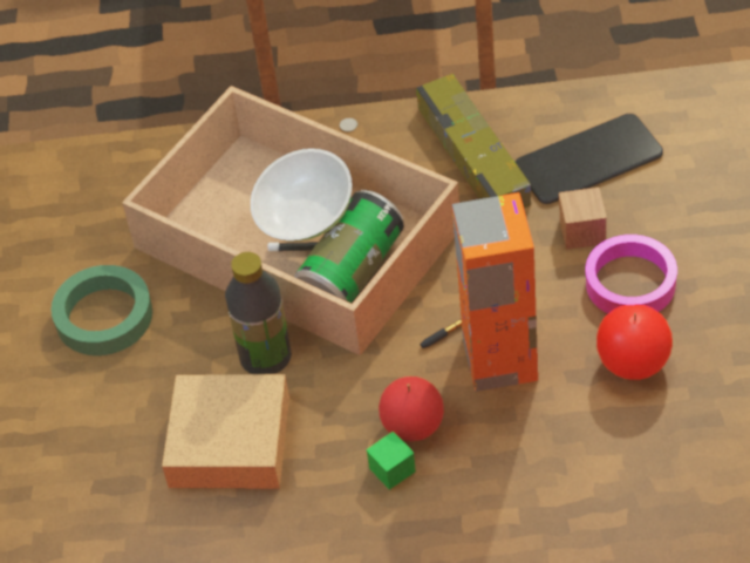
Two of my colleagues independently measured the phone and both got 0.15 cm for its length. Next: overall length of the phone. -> Roughly 0.15 m. The 0.15 cm figure must have the wrong number or unit.
